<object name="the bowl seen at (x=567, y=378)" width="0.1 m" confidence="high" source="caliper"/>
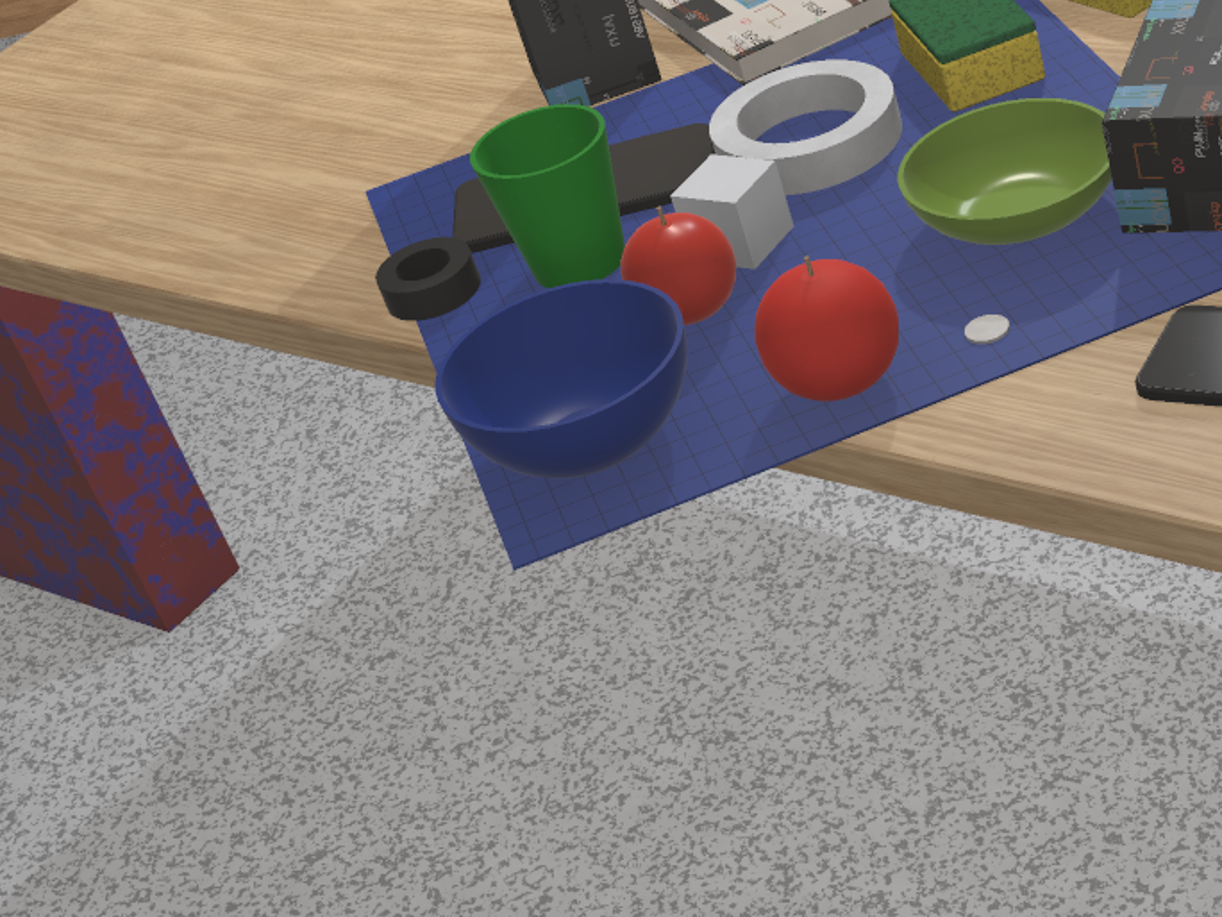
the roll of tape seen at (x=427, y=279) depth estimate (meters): 1.11
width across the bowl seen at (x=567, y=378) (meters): 0.1
